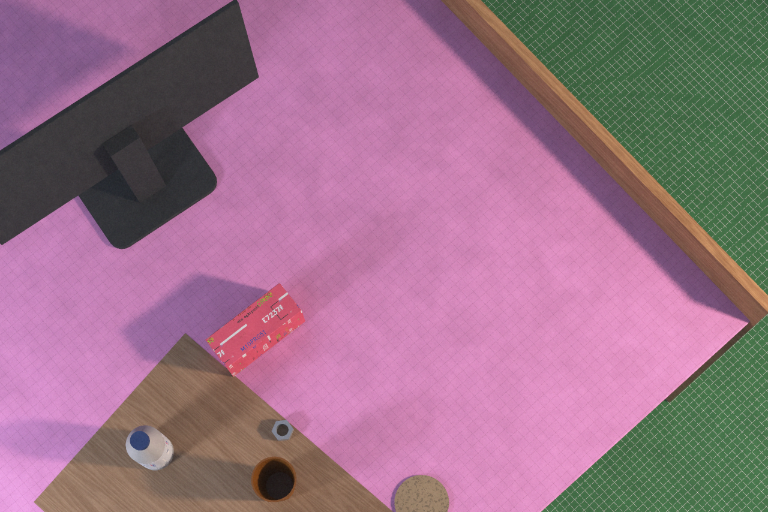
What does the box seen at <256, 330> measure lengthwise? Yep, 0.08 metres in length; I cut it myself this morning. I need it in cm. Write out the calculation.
True span ≈ 8.0 cm (given)
Answer: 8.0 cm
